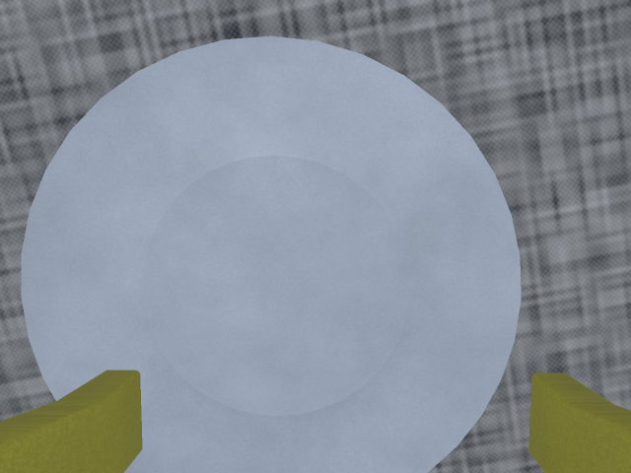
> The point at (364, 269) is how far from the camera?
About 18.2 centimetres
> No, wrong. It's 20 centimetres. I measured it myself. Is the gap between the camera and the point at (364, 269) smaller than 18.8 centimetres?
No
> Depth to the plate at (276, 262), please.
About 20.1 centimetres
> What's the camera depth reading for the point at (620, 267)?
About 20 centimetres
